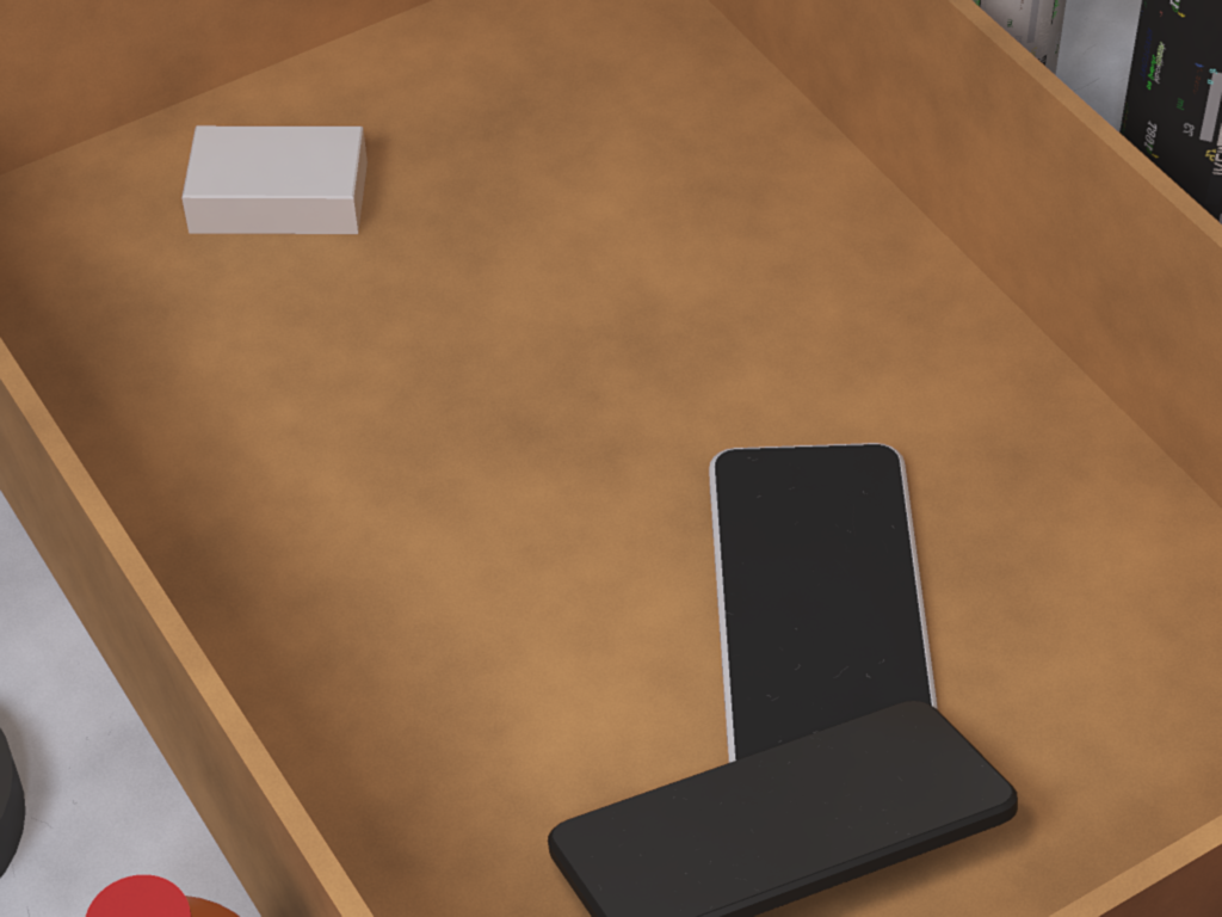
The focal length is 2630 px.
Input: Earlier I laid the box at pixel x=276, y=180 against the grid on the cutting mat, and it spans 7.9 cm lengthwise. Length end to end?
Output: 7.9 cm
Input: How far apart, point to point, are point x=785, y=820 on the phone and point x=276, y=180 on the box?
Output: Approx. 40.3 cm
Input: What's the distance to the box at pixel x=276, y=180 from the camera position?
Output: Approx. 116.4 cm
